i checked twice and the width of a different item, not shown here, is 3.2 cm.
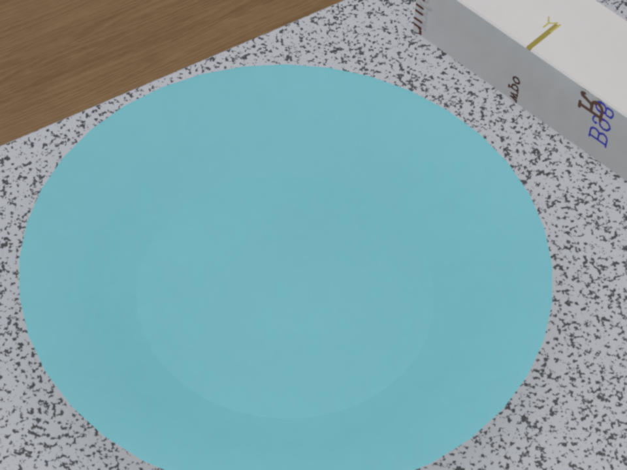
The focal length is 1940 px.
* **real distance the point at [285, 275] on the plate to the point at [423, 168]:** 7.3 cm.
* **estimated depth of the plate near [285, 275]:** 75.4 cm.
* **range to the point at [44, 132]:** 79.9 cm.
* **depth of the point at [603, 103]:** 77.4 cm.
